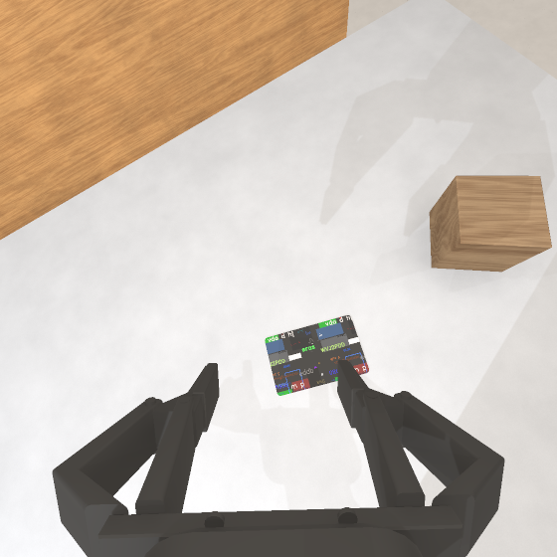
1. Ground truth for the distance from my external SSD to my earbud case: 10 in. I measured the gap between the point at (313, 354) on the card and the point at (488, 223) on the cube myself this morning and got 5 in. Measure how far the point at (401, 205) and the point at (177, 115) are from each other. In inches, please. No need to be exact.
13 in
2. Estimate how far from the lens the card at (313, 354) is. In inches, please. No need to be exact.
7 in
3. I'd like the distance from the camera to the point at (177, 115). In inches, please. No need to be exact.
15 in
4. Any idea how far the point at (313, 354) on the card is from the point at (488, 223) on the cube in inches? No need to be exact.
5 in
